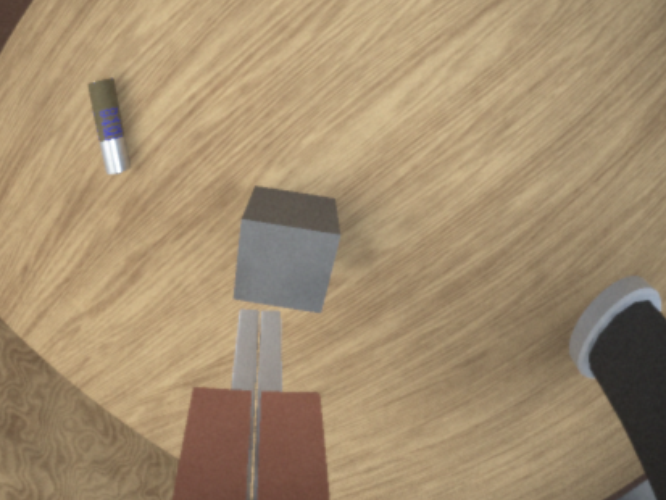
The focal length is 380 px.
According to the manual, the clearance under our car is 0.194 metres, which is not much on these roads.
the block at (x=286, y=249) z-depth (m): 0.166
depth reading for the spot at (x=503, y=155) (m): 0.193
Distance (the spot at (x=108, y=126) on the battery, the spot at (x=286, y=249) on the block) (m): 0.109
